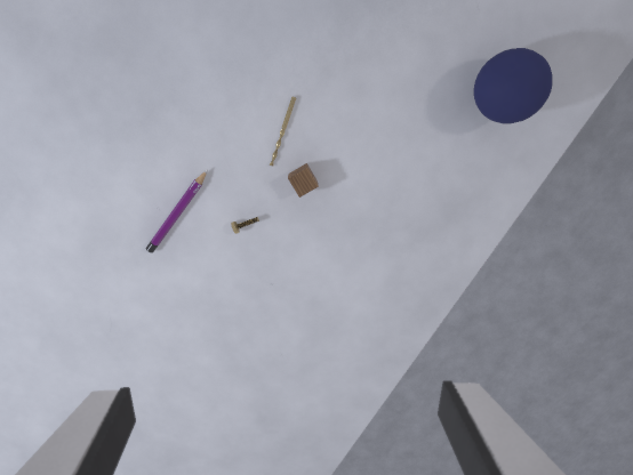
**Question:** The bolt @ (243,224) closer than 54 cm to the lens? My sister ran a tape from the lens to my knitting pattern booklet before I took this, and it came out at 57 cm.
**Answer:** yes

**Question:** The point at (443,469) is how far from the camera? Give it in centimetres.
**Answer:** approximately 176.1 cm

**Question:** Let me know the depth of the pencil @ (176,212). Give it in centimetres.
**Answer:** approximately 39.7 cm

